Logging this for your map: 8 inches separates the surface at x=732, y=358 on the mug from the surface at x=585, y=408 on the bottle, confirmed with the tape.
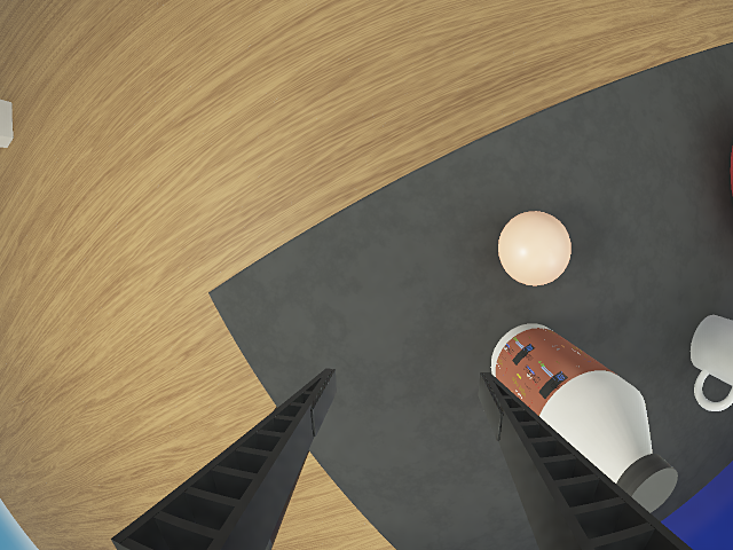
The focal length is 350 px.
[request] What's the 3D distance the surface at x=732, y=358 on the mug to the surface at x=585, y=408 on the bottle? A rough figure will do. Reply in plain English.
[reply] The 3D distance between the surface at x=732, y=358 on the mug and the surface at x=585, y=408 on the bottle comes to 8 inches.
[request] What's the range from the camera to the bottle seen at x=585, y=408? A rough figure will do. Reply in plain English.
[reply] Along the camera's viewing axis, the bottle seen at x=585, y=408 is 5 inches out.
